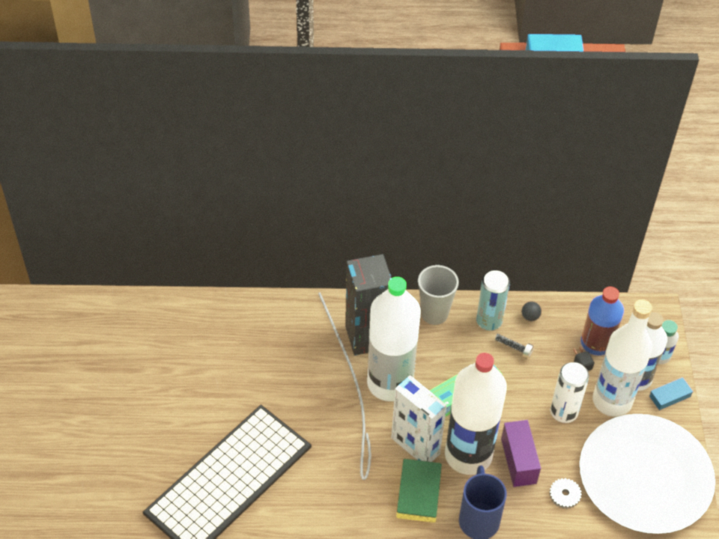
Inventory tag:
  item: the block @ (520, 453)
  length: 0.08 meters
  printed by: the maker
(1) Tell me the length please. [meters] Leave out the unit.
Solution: 0.08
